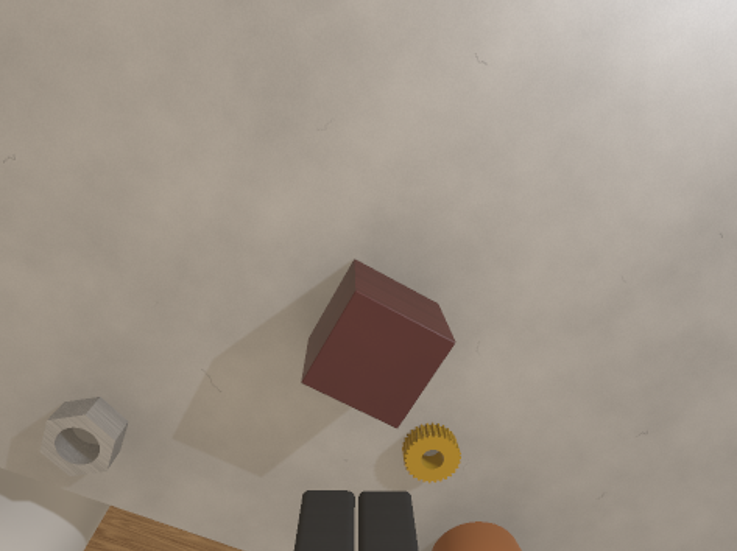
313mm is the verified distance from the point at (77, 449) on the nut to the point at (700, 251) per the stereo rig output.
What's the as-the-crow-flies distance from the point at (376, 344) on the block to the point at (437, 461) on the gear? Approximately 98mm.
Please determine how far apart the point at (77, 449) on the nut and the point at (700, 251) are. 313mm.
